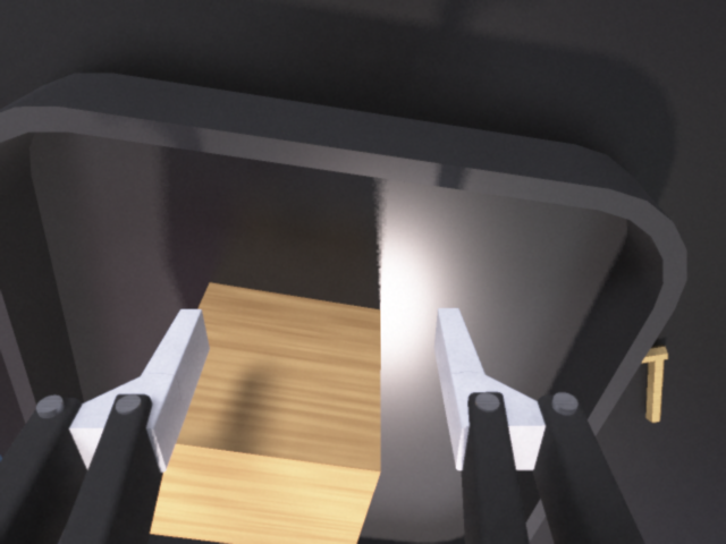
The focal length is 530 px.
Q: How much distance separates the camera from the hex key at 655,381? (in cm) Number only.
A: 21.7
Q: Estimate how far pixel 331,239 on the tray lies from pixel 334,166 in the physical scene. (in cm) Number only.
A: 4.9
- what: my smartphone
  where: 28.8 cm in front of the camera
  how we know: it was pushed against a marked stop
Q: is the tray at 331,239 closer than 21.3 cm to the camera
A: Yes
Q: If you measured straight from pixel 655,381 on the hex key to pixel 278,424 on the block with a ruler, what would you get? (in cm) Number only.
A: 15.7
